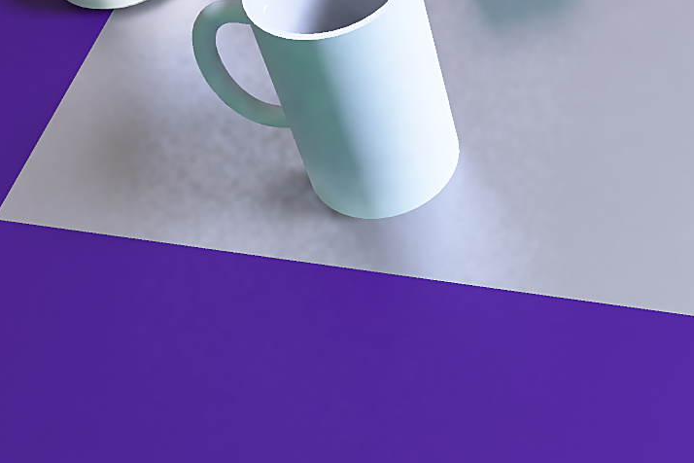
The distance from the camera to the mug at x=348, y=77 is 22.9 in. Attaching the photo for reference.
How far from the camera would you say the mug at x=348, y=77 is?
That's 22.9 in.
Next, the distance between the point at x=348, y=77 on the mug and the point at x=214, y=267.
It comes to 5.3 in.
